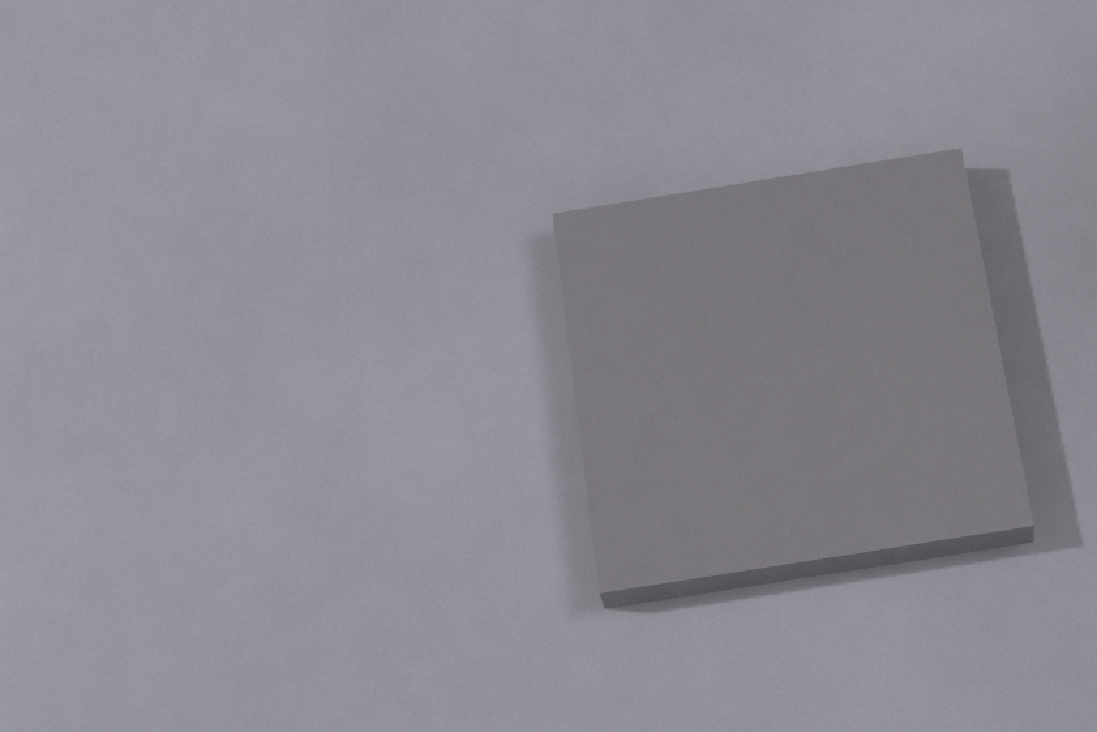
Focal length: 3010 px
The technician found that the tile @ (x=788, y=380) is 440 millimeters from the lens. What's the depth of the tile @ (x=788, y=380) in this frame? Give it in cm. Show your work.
Distance = 44.0 cm (given)
There's nothing to calculate: the depth is 44.0 cm.
